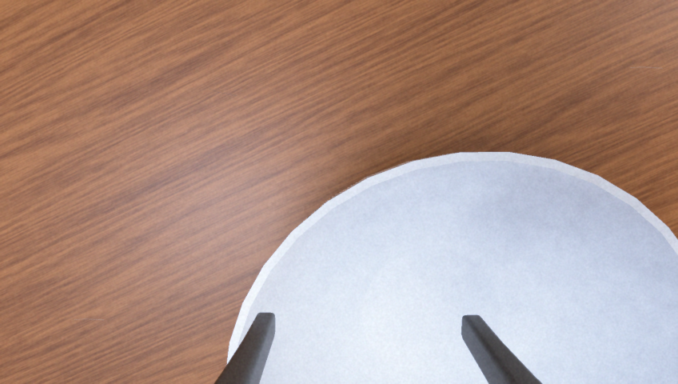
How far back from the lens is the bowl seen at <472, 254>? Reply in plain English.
The bowl seen at <472, 254> sits 21.2 cm from the camera.
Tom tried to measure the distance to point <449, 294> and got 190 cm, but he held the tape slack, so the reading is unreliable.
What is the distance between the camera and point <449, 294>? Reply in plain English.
In camera coordinates, point <449, 294> has a depth of 21.6 cm.
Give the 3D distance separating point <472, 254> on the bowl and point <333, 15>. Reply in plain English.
From point <472, 254> on the bowl to point <333, 15> it is 13.9 cm.
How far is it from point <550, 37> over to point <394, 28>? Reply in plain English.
The segment joining point <550, 37> and point <394, 28> has a length of 7.6 cm.
